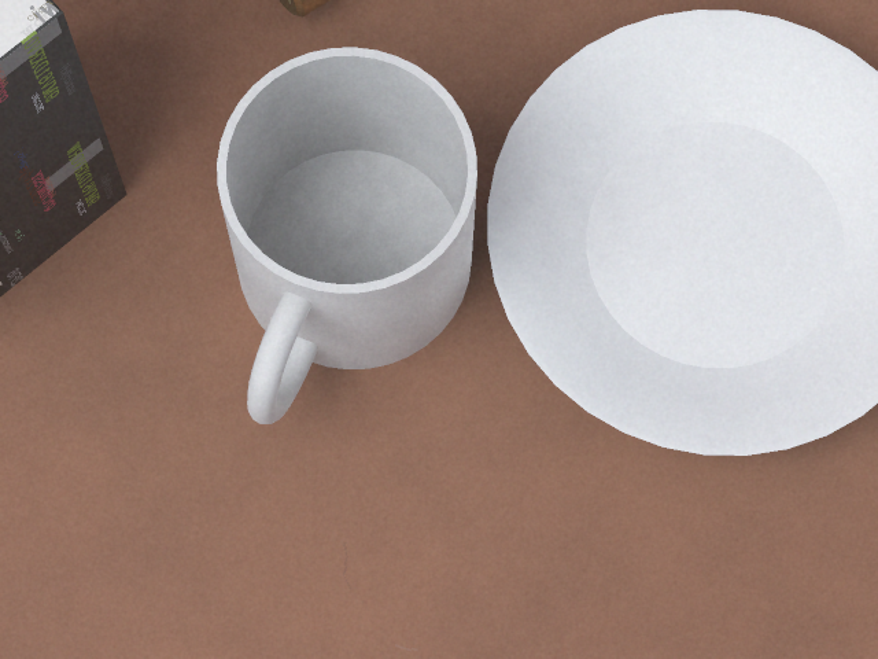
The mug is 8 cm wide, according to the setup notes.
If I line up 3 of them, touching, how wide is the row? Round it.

24 cm

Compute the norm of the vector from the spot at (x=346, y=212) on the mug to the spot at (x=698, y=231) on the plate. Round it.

13 cm

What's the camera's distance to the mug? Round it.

91 cm

